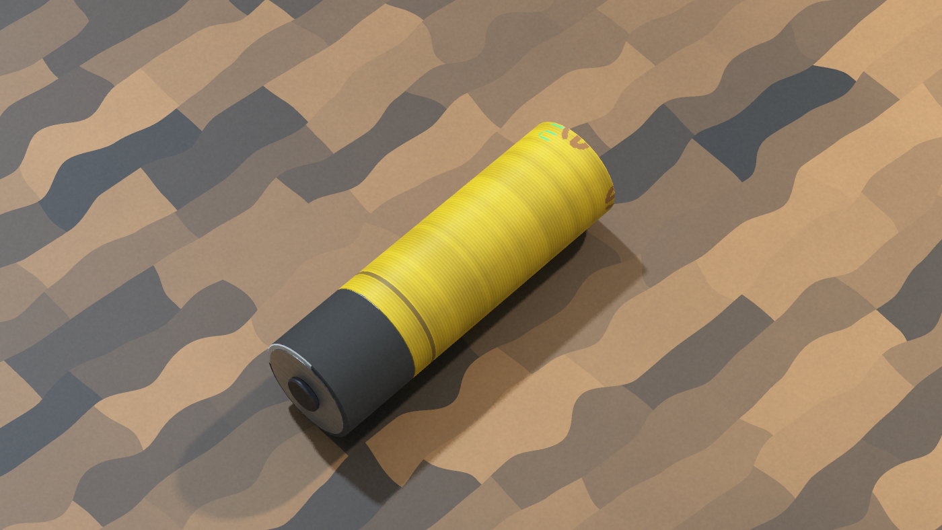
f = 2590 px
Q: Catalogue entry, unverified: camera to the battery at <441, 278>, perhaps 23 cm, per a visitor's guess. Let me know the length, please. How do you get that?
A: Depth ≈ 47.1 cm
Opposite edges: (292, 403), (594, 151)
Size in the image = sqrt((594 - 292)^2 + (403 - 151)^2) = 393 px
Actual size = depth * size in the image / focal length = 47.1 * 393 / 2590 = 7.1 cm
